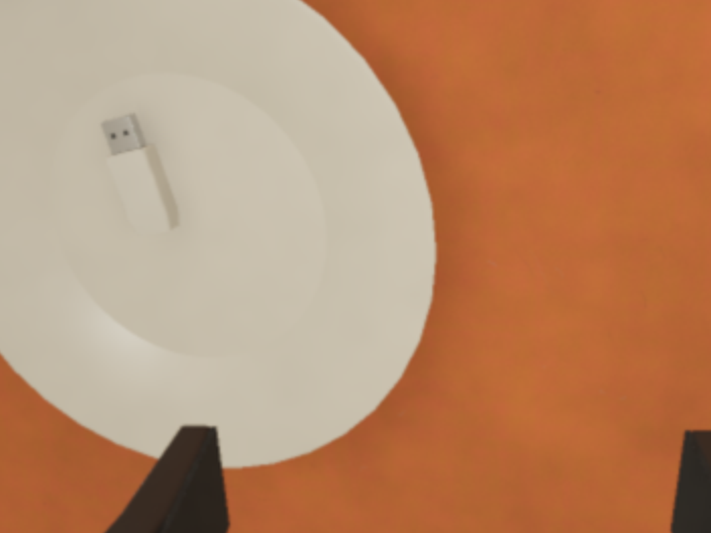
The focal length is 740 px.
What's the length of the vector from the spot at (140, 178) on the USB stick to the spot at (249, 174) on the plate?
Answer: Around 1.5 in.
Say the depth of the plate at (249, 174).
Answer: Around 10.5 in.
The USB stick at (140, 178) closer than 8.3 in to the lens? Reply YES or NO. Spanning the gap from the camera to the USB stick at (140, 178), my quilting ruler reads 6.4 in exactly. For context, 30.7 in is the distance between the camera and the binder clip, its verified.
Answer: YES.
